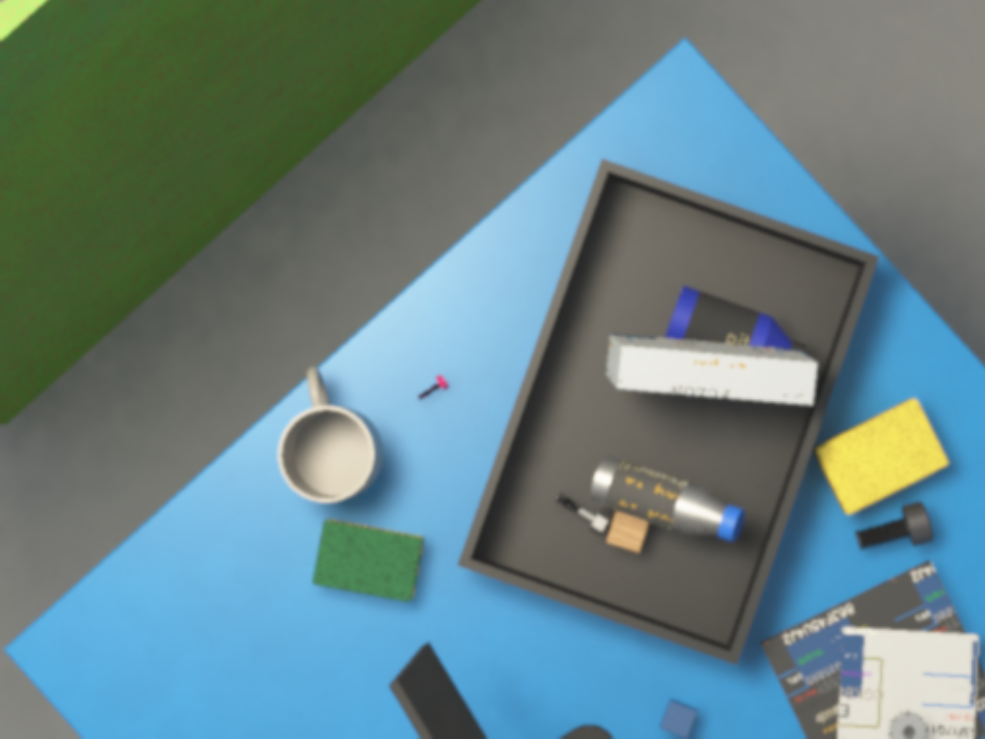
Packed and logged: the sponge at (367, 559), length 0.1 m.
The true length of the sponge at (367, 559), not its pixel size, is 0.1 m.
